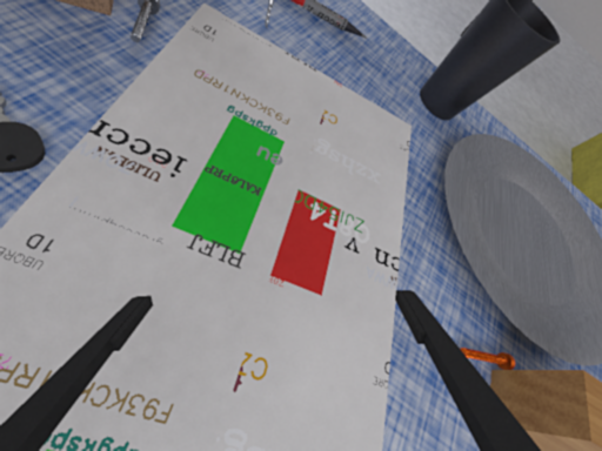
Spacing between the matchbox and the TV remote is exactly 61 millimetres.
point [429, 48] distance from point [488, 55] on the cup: 1861 millimetres
